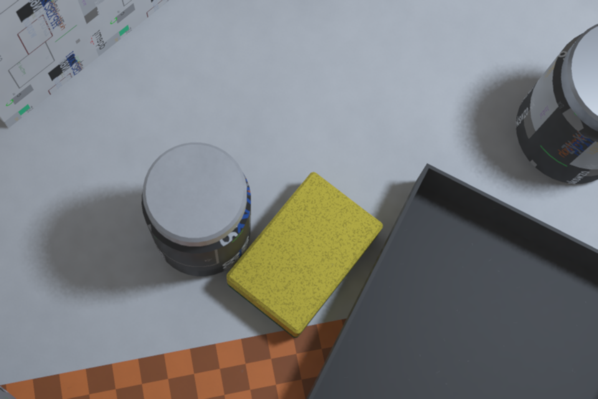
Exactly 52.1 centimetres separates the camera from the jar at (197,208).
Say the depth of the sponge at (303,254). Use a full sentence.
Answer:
The sponge at (303,254) has a depth from the camera of 59.1 centimetres.
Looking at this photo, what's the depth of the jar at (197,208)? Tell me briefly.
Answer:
The depth at the jar at (197,208) is 52.1 centimetres.
